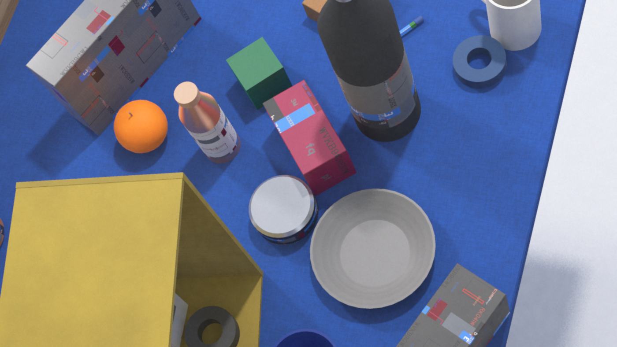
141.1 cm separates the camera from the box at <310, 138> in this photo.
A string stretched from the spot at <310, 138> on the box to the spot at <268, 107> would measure 7.3 cm.
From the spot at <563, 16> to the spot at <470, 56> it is 13.2 cm.
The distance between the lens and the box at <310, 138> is 141.1 cm.
